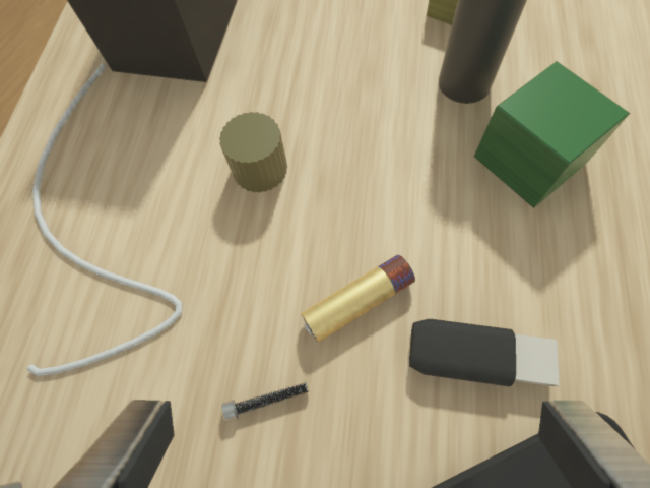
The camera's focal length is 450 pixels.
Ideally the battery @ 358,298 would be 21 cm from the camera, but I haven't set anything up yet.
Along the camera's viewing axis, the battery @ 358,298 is 19 cm out.
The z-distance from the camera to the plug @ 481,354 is 18 cm.
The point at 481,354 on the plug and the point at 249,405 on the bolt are 9 cm apart.
